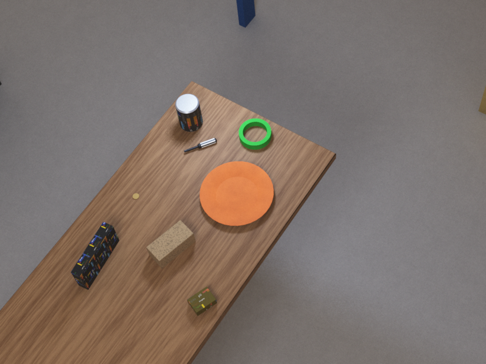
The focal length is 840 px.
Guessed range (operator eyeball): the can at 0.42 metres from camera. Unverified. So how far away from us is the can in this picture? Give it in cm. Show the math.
Real span ≈ 7.1 cm
Opposite edges: (178, 115), (200, 110)
Span in the image = √((200 − 178)² + (115 − 110)²) = 23 px
Depth = focal length × real span ÷ span in the image = 840 × 7.1 ÷ 23 = 259.3 cm
